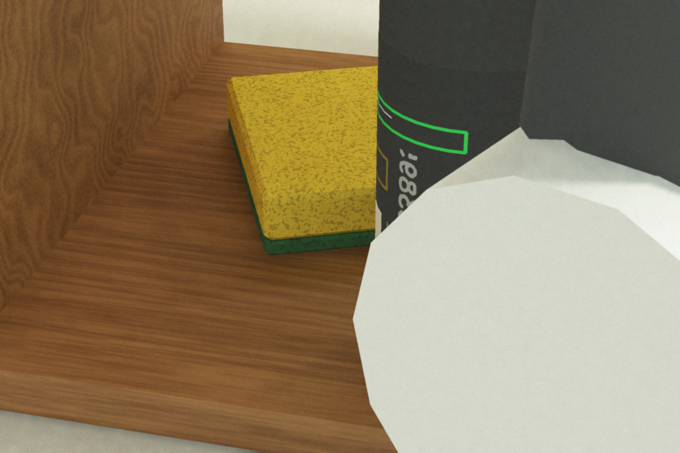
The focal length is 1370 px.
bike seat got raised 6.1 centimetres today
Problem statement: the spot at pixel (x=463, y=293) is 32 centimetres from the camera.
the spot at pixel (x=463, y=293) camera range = 32 centimetres
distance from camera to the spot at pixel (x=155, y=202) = 68 centimetres
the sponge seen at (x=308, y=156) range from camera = 65 centimetres
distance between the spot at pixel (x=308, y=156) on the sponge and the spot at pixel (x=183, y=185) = 8 centimetres
